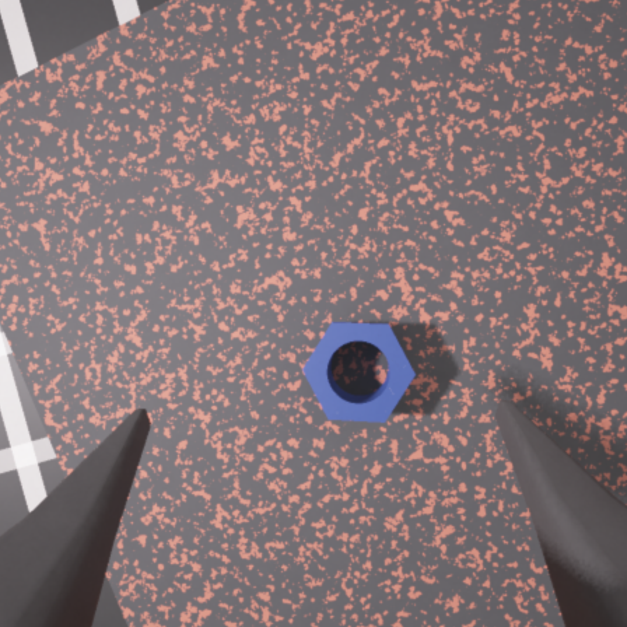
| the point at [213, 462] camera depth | 22cm. |
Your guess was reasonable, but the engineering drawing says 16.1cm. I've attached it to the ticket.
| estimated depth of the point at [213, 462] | 16.1cm. |
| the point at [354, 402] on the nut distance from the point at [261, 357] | 3.5cm. |
